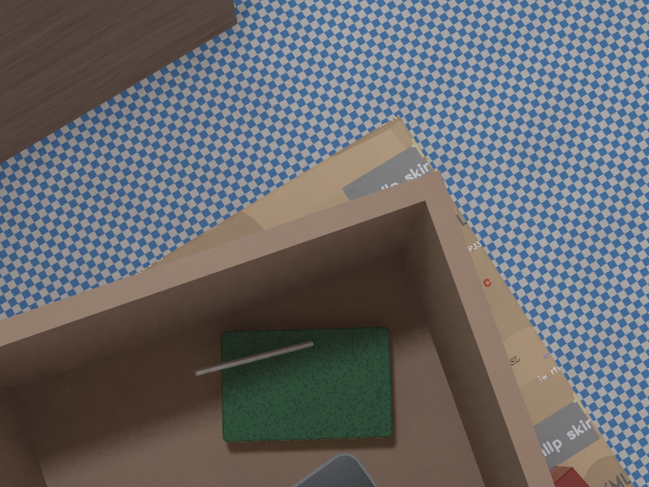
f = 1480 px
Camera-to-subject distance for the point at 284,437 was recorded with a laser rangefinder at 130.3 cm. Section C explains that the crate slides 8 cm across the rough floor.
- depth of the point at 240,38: 232.6 cm
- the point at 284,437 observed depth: 130.3 cm
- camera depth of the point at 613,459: 134.2 cm
